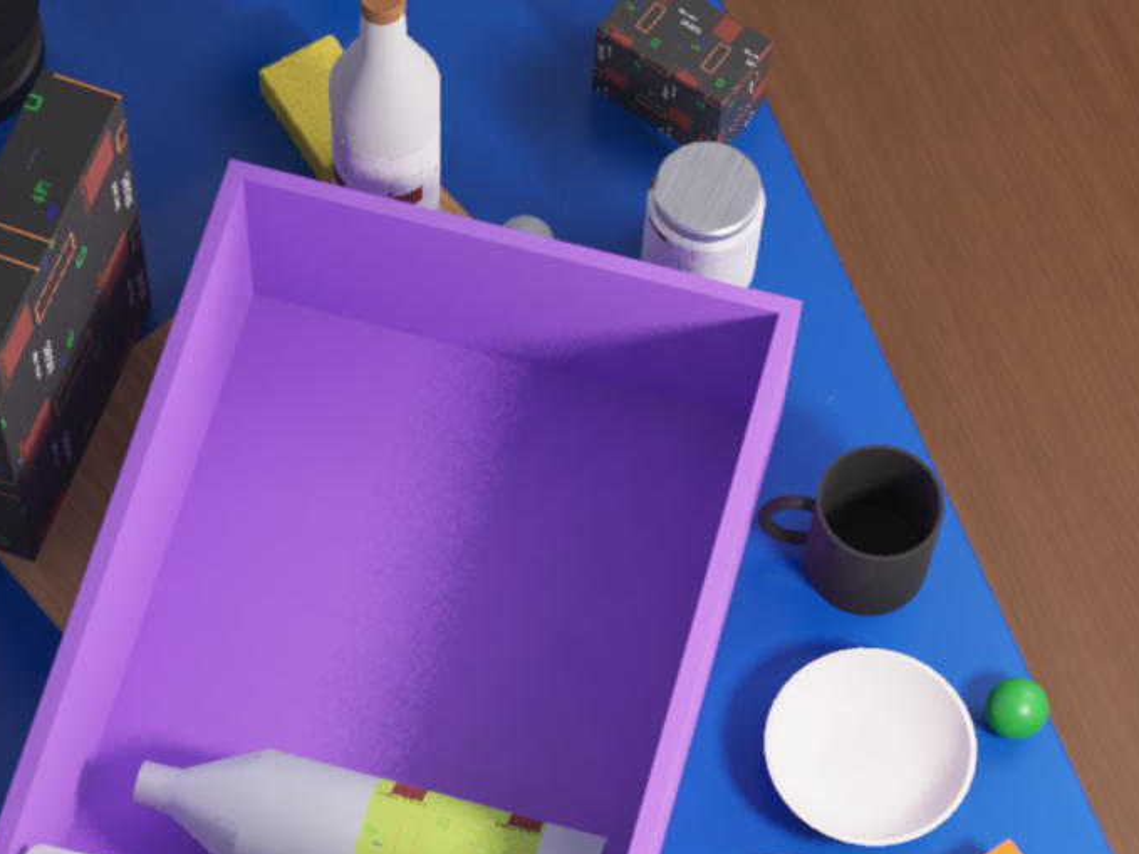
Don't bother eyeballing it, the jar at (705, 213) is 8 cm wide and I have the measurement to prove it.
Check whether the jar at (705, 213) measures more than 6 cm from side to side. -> yes
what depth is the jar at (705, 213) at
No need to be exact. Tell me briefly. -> Relative to the camera, the jar at (705, 213) sits at a depth of 267 cm.
